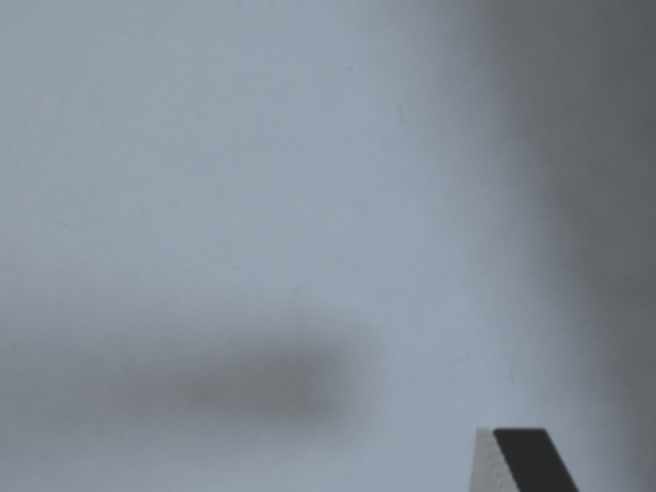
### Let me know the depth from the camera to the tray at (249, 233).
~13.7 centimeters

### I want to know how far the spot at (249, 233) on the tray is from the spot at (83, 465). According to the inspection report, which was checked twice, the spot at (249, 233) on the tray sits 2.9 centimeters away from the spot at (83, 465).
2.9 centimeters

